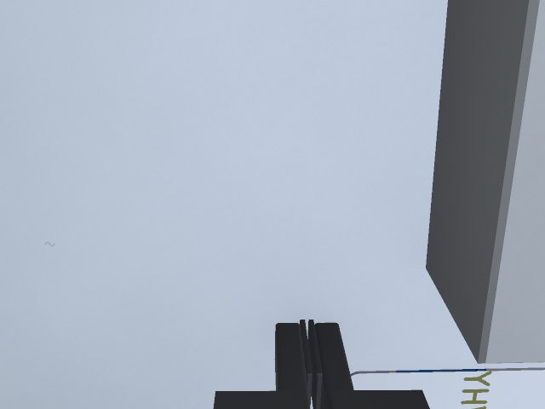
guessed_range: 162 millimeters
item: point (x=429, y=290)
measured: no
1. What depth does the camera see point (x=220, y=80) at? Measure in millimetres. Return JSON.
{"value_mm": 88}
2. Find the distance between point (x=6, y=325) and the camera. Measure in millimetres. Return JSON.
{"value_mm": 111}
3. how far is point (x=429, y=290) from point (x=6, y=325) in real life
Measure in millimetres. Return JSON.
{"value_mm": 97}
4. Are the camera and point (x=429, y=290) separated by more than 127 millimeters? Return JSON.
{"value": false}
